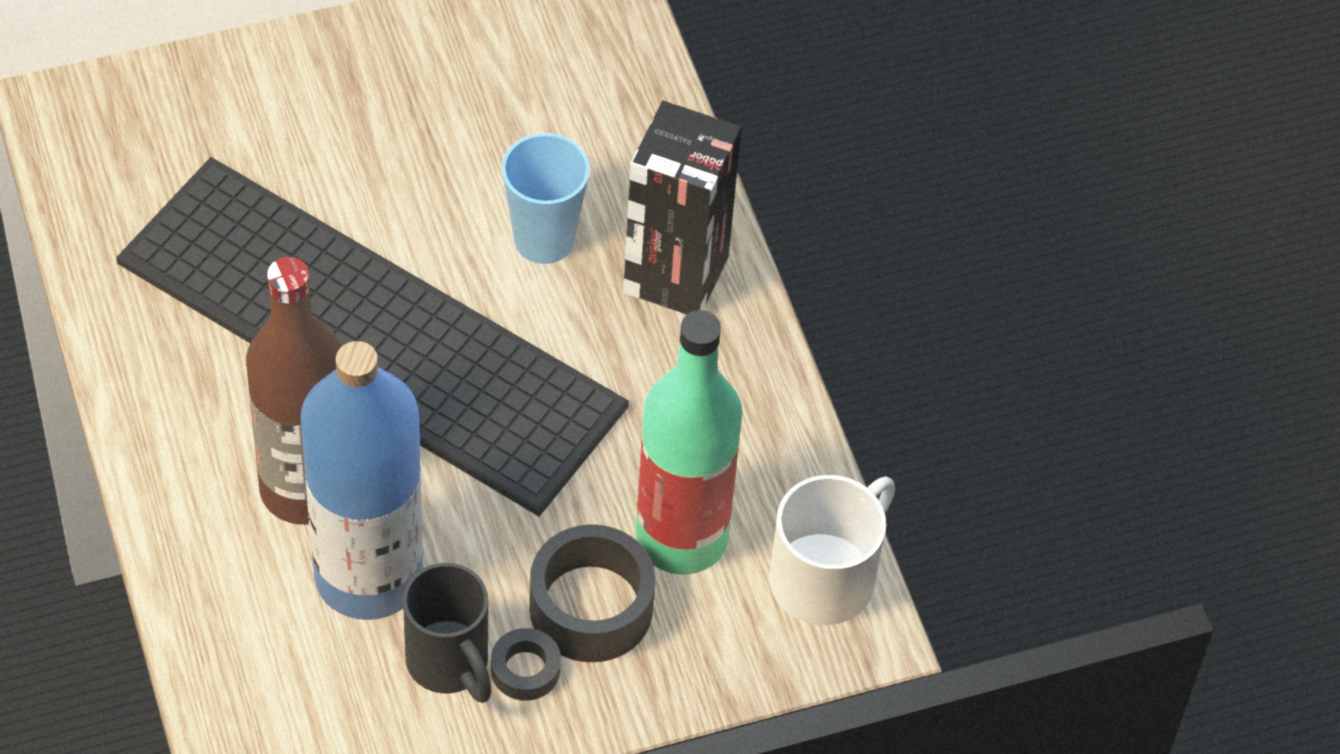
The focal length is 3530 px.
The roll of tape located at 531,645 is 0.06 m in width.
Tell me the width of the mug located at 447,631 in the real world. About 0.07 m.
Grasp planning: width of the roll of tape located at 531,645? 0.06 m.
